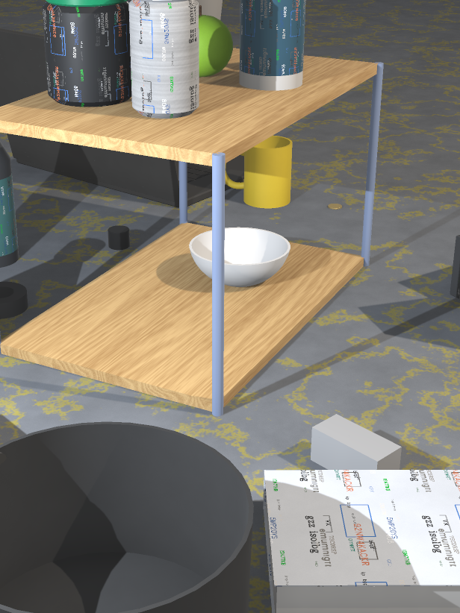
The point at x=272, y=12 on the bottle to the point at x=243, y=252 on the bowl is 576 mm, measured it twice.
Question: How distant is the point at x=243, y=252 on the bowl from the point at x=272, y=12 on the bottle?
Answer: 576 mm

